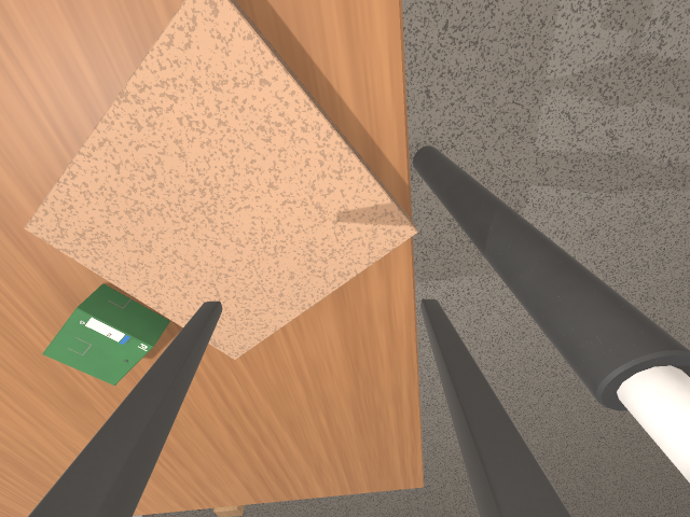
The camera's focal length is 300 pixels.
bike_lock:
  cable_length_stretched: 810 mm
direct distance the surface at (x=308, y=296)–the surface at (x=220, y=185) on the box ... 94 mm
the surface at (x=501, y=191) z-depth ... 1052 mm
